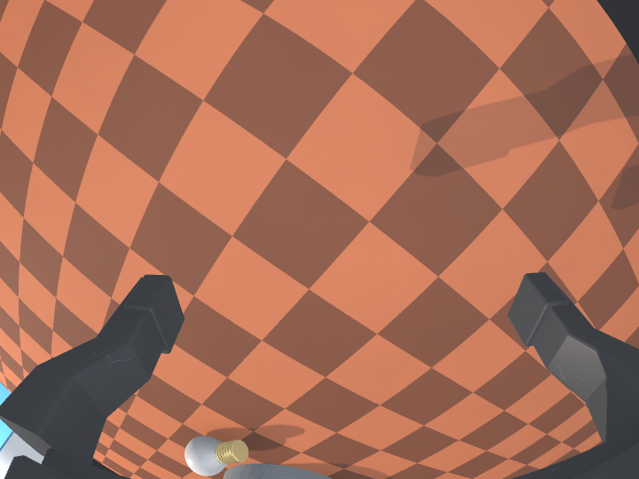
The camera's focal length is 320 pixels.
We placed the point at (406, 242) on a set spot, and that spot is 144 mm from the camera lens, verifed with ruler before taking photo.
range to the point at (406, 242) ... 144 mm
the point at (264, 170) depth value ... 135 mm
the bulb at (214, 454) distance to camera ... 198 mm
